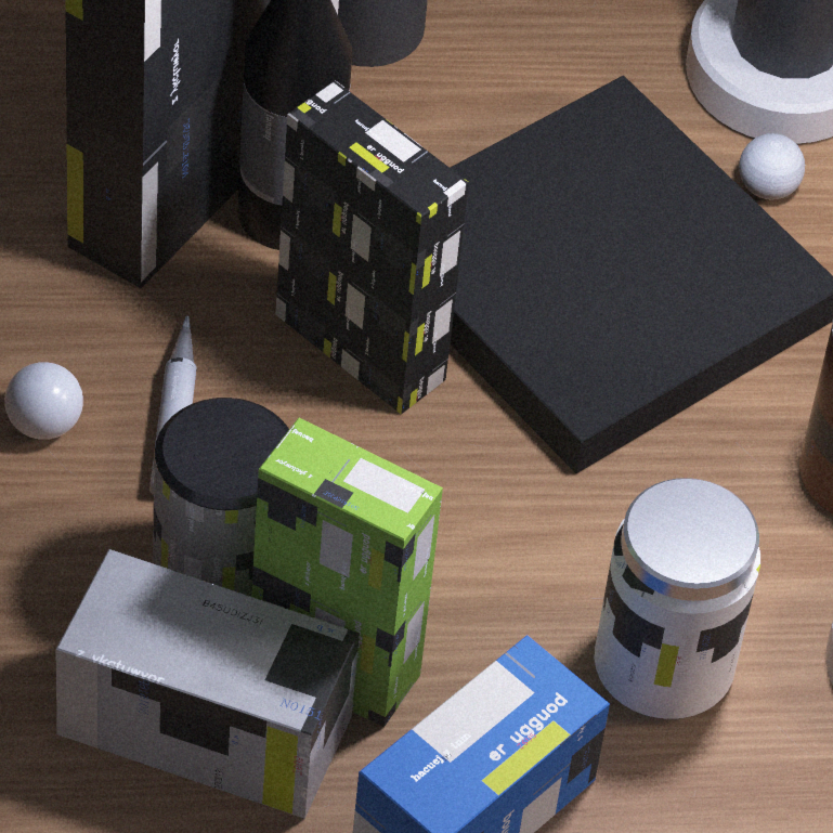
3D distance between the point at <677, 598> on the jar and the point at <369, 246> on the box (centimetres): 28
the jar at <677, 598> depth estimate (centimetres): 194
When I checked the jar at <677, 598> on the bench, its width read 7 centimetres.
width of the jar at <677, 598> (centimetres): 7
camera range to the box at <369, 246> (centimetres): 189
